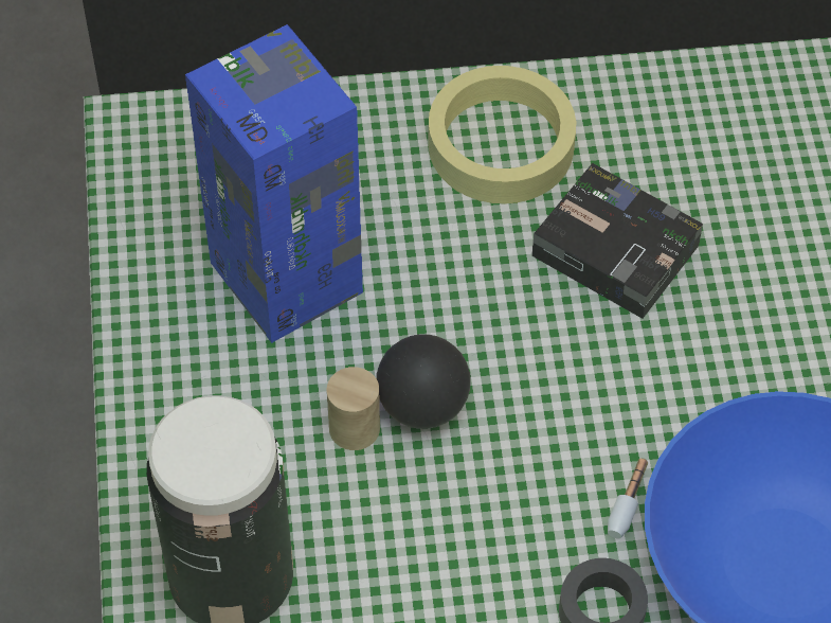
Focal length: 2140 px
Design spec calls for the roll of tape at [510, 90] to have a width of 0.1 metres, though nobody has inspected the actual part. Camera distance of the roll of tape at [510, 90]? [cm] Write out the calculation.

Real size ≈ 9.5 cm
Endpoints: (429, 134), (575, 134)
Size in the image = 575 - 429 = 146 px
Depth = focal length * real size / size in the image = 2140 * 9.5 / 146 = 139.2 cm
